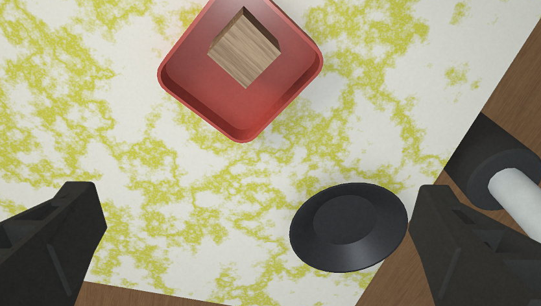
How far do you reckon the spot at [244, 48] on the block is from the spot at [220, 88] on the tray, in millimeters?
75mm
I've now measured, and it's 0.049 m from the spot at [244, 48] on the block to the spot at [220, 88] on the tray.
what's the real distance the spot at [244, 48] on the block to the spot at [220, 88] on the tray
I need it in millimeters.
49mm
